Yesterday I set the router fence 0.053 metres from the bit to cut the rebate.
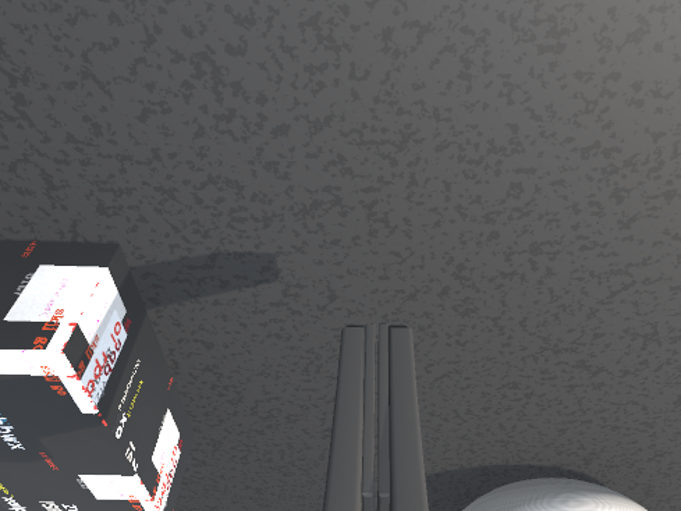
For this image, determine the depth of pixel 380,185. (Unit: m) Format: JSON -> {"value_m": 0.142}
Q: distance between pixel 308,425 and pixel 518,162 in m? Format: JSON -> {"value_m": 0.154}
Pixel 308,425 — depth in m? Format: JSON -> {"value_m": 0.236}
